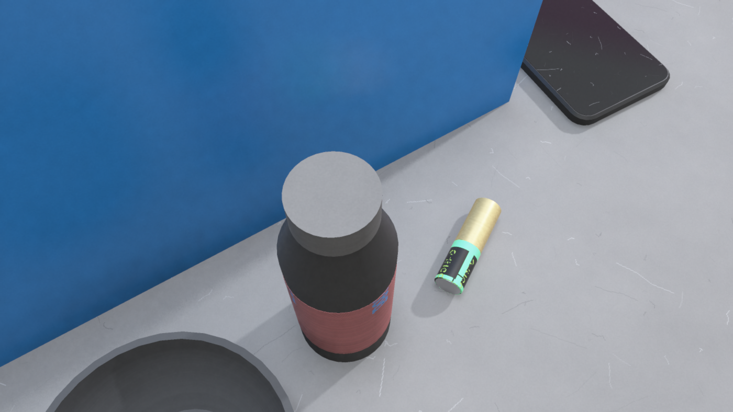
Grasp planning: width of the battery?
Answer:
1.4 cm
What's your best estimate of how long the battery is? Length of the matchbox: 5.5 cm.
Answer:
5.2 cm
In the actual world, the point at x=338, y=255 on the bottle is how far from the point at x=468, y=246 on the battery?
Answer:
11.4 cm
